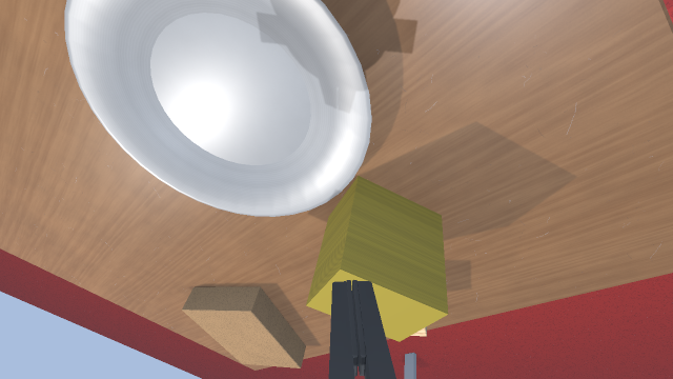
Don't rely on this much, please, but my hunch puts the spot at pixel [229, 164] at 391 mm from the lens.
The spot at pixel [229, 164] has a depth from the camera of 303 mm.
